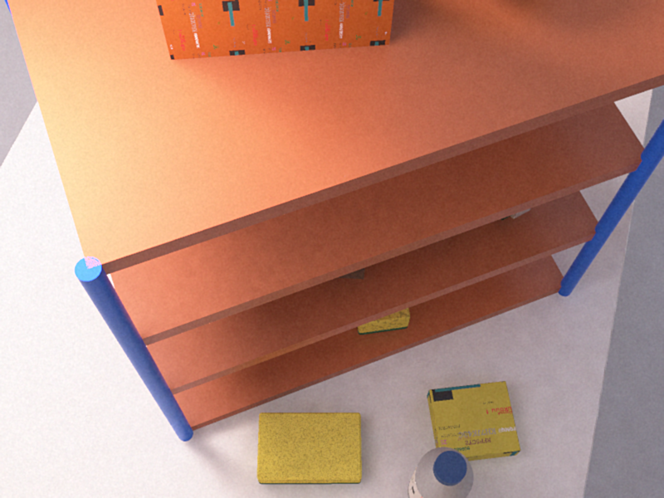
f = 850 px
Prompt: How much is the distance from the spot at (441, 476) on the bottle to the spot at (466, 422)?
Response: 14.2cm.

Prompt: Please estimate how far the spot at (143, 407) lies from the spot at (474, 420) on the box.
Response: 36.4cm.

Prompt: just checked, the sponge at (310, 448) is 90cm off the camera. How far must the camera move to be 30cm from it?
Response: 60cm.

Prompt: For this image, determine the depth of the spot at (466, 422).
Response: 91.7cm.

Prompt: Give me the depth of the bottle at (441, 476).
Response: 78.3cm.

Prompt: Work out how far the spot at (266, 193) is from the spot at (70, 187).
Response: 13.1cm.

